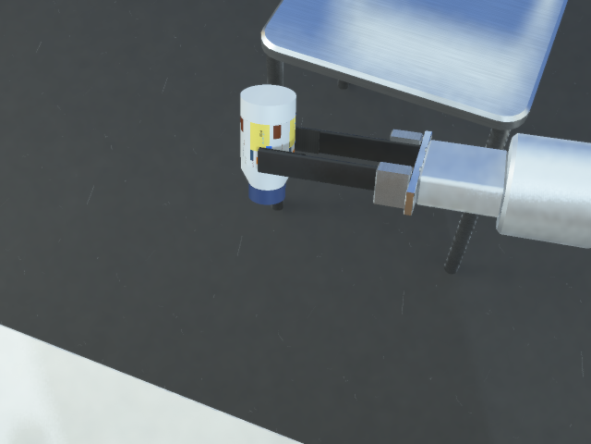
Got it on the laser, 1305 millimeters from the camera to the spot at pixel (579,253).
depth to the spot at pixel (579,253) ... 1305 millimeters
